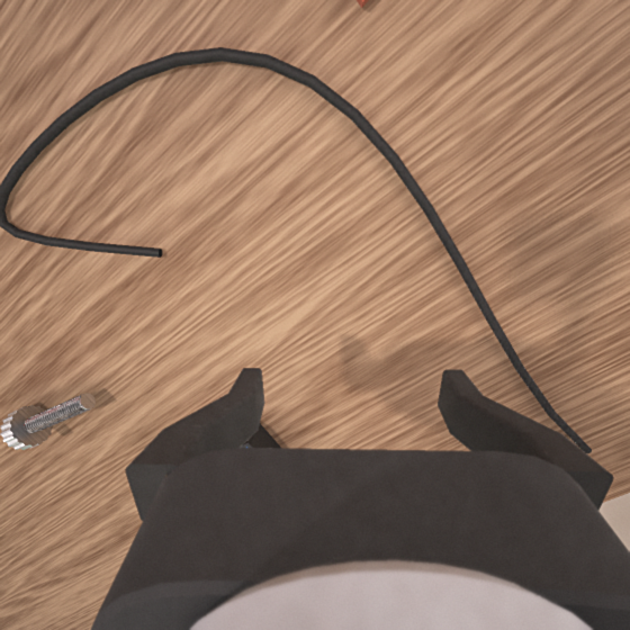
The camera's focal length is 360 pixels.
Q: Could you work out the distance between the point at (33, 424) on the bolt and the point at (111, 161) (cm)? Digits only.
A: 18.6
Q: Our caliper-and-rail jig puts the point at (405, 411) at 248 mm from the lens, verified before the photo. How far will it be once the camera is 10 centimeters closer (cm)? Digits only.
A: 14.8
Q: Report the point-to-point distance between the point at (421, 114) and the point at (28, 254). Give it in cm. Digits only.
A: 23
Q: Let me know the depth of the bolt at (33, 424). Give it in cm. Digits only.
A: 24.4
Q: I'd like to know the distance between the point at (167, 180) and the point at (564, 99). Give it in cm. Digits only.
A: 19.6
